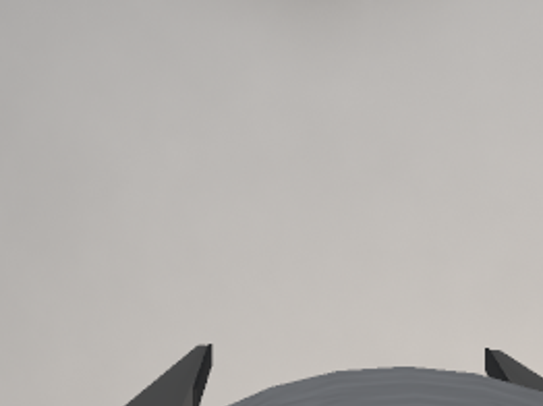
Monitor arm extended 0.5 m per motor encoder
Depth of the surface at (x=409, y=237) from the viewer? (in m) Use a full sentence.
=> The surface at (x=409, y=237) sits 0.257 m from the camera.
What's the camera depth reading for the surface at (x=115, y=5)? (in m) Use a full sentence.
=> The z-distance from the camera to the surface at (x=115, y=5) is 0.274 m.
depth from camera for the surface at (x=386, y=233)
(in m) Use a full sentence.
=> The depth of the surface at (x=386, y=233) is 0.259 m.
